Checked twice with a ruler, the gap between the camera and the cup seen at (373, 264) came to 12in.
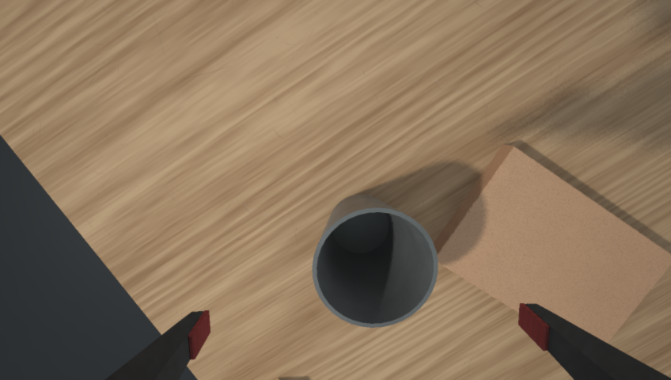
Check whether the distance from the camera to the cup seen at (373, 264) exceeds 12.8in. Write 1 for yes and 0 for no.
0
